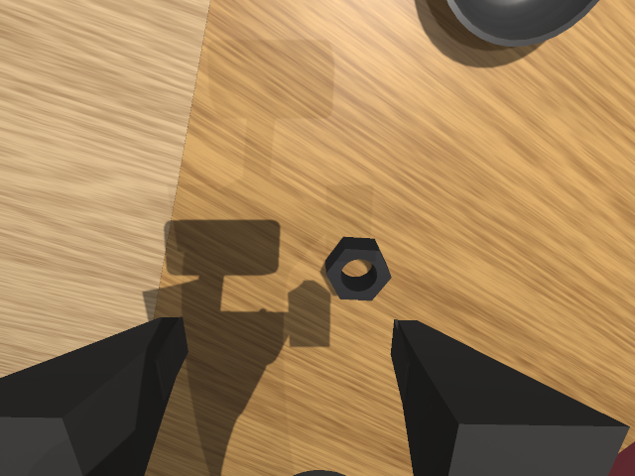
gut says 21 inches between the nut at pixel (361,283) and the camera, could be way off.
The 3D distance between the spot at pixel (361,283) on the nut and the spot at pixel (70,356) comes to 8 inches.
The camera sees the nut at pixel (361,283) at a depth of 11 inches.
